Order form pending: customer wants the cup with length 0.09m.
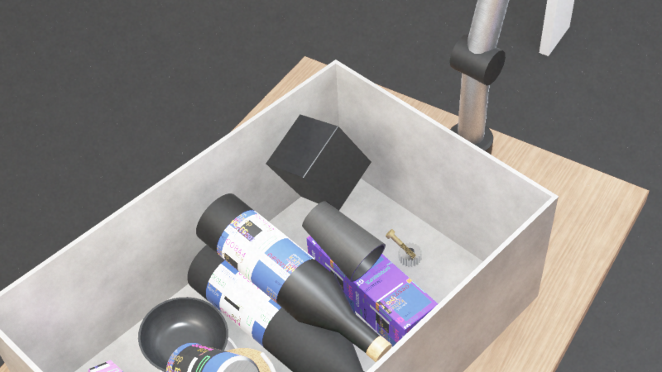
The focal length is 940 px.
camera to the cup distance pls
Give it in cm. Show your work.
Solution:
True span ≈ 11.8 cm
Edge pixels: (313, 208), (372, 266)
Span in pixels = √((372 - 313)² + (266 - 208)²) = 83 px
Depth = focal length × true span / span in pixels = 940 × 11.8 / 83 = 133.6 cm
